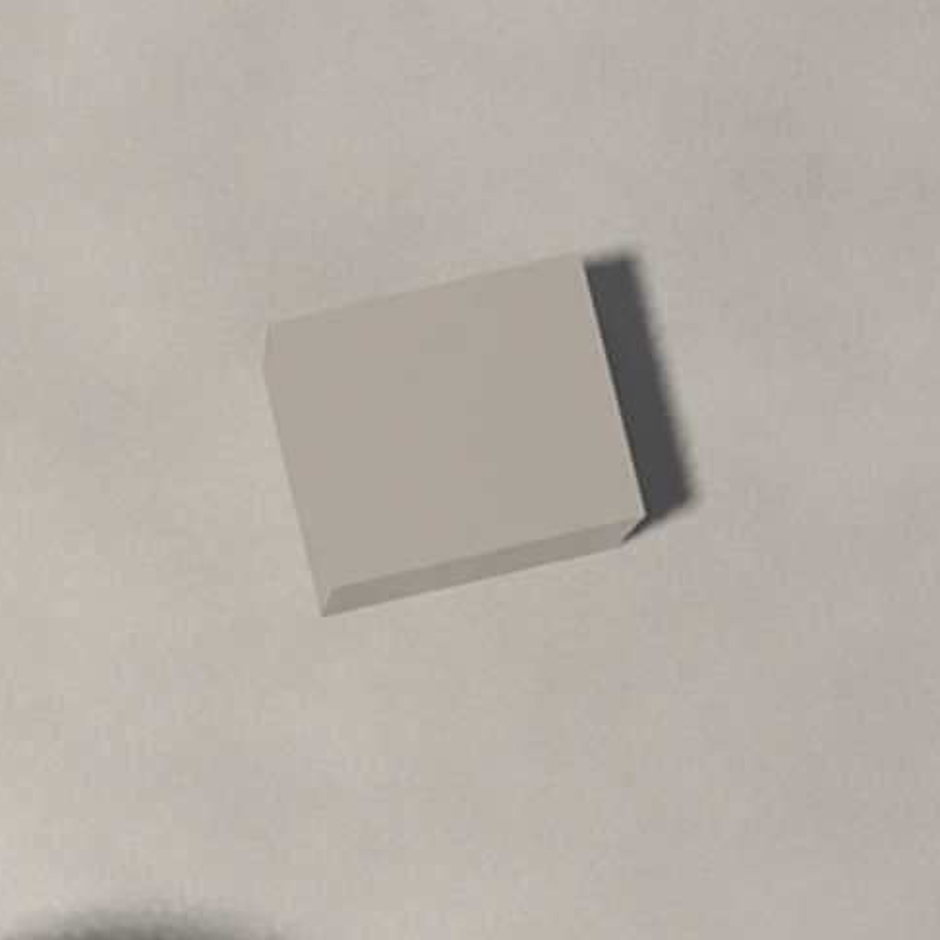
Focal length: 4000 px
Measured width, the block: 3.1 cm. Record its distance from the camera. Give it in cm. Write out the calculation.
Real size ≈ 3.1 cm (given)
Edges: (288, 472), (613, 395)
Size in the image = sqrt((613 - 288)^2 + (472 - 395)^2) = 334 px
Distance from the camera = focal length * real size / size in the image = 4000 * 3.1 / 334 = 37.1 cm
